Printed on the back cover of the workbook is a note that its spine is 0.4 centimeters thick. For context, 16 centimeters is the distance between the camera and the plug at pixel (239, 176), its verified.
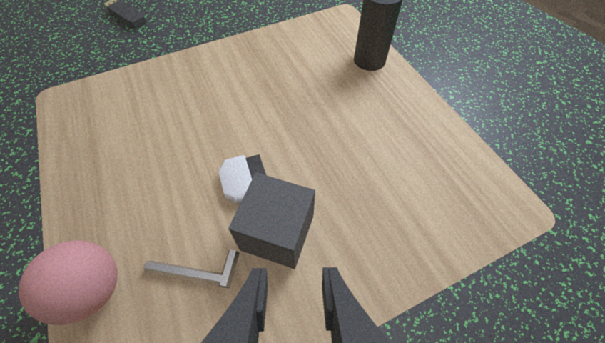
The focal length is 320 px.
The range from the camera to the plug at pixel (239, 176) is 16 centimeters.
